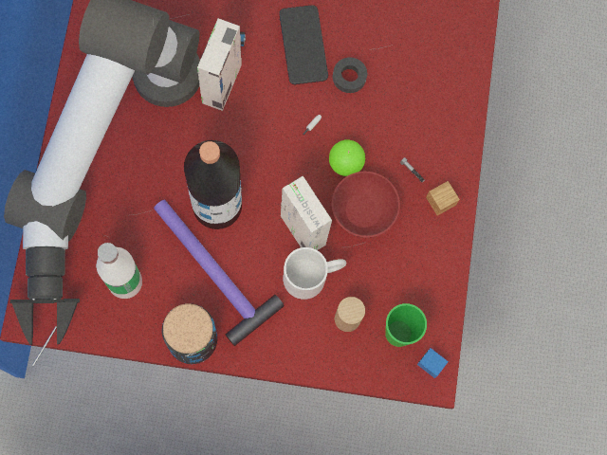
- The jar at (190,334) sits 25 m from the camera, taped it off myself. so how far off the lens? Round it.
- Roughly 1.8 m. The 25 m figure must have the wrong number or unit.
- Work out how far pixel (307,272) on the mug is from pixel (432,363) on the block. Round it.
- 0.3 m
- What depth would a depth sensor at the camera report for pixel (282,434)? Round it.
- 2.5 m
